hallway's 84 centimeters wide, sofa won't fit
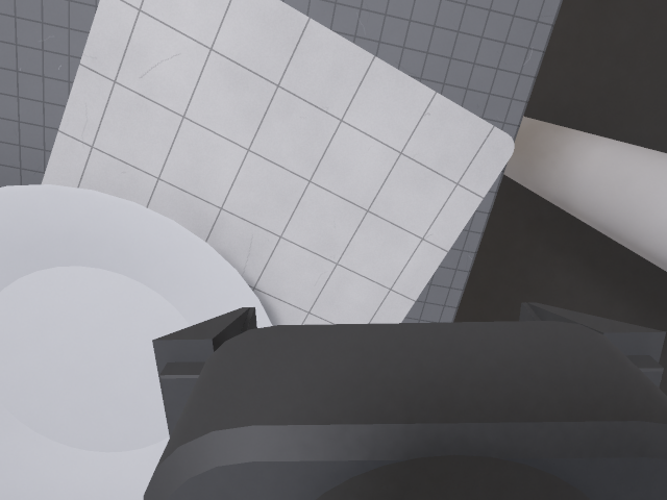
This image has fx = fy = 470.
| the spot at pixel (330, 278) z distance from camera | 26.6 centimeters |
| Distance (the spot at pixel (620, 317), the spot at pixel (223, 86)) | 55.2 centimeters |
